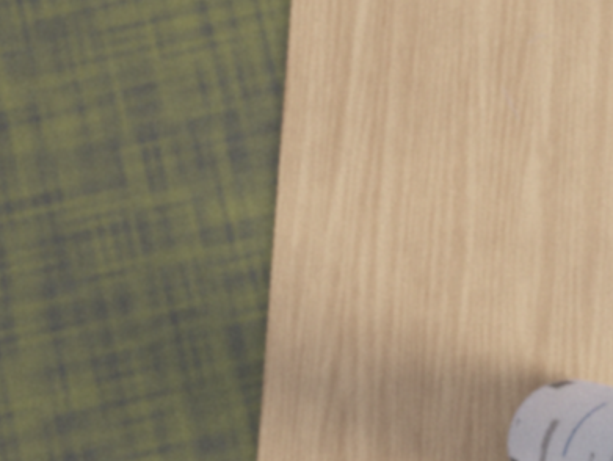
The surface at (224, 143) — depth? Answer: 42.3 cm
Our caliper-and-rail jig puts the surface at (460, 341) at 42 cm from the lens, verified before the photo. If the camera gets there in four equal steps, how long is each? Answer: 10.5 cm
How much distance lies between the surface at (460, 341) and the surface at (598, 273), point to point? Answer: 6.4 cm
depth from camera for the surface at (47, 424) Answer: 41.8 cm
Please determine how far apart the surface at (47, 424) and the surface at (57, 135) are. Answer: 12.2 cm
